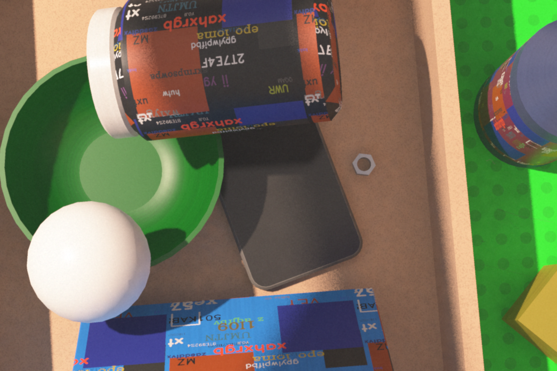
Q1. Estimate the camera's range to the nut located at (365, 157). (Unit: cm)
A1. around 69.4 centimeters

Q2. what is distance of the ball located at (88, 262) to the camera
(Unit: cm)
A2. around 57.6 centimeters

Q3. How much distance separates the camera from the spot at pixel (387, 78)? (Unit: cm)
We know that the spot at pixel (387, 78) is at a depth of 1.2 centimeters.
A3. I think there's been a mix-up: it looks like 70.7 centimeters, not 1.2 centimeters.

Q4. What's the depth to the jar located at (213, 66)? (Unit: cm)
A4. around 57.1 centimeters

